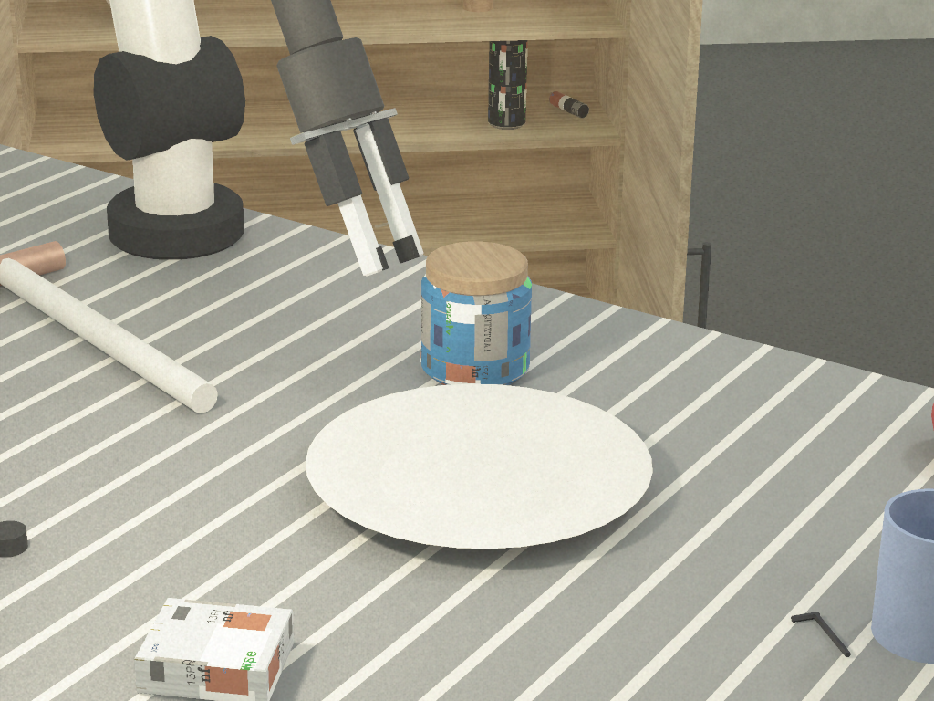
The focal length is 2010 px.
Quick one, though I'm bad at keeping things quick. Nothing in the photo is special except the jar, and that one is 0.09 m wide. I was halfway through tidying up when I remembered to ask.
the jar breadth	0.09 m.
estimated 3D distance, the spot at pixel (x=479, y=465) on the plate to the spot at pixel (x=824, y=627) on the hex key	0.32 m.
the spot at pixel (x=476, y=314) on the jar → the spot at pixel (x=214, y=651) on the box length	0.46 m.
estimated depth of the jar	1.64 m.
